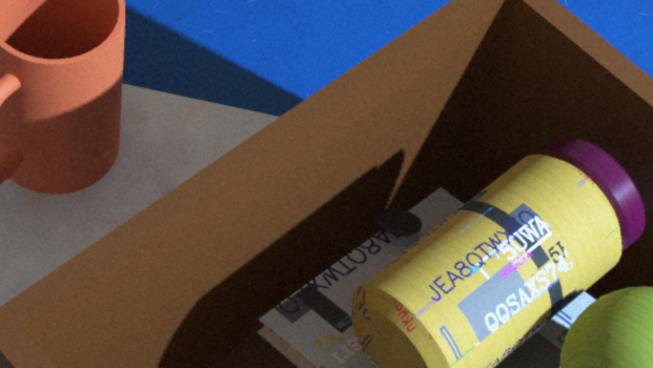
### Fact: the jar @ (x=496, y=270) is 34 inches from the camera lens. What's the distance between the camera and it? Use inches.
34 inches

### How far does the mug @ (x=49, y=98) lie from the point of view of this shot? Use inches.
39.5 inches

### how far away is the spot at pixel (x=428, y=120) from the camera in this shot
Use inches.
39.7 inches

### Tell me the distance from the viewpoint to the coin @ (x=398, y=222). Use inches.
38.7 inches

